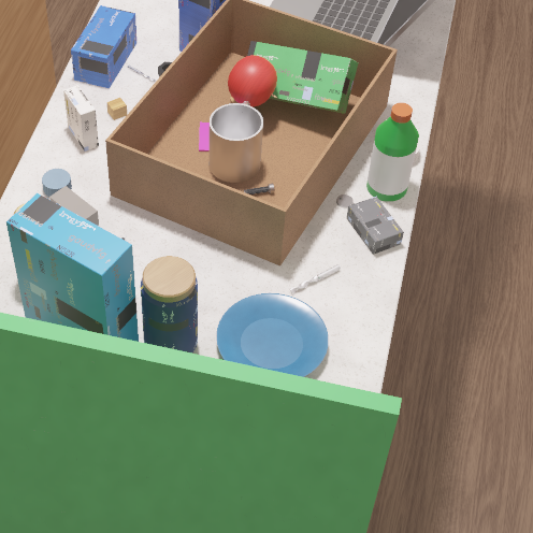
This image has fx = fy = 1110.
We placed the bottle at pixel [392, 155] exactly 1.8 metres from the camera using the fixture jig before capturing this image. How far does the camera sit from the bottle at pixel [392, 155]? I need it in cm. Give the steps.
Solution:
Distance from the camera ≈ 180.0 cm (given)
So the depth is 180.0 cm.
